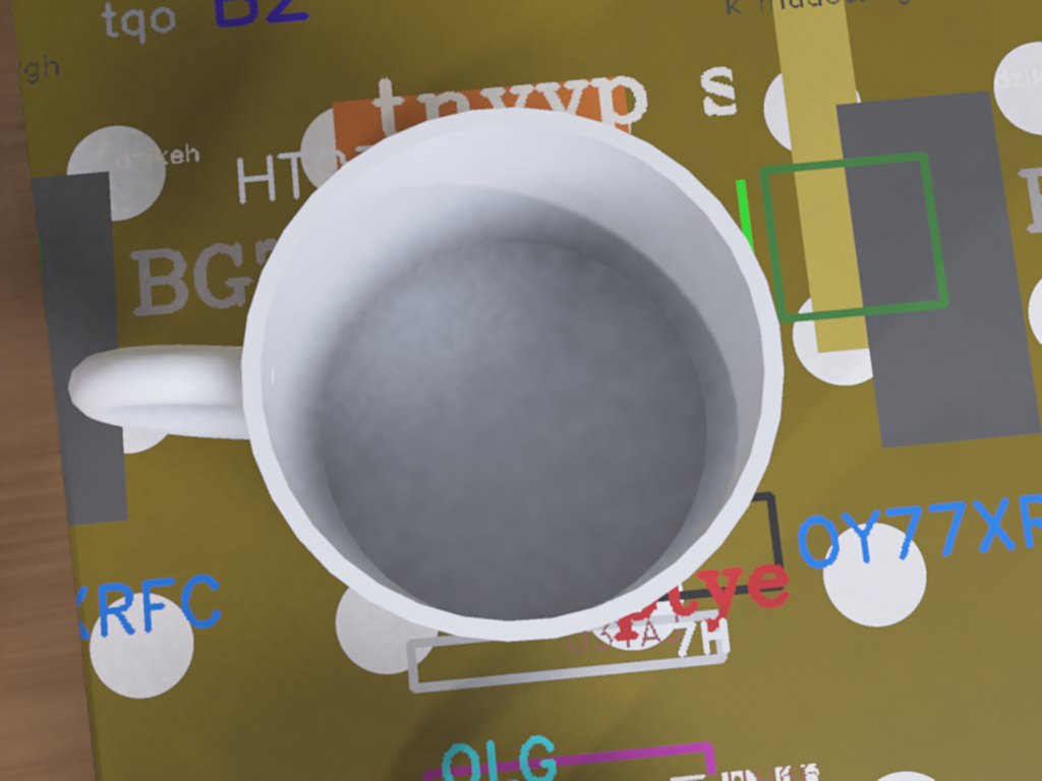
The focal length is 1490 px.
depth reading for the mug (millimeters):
313
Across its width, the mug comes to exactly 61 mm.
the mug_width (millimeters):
61
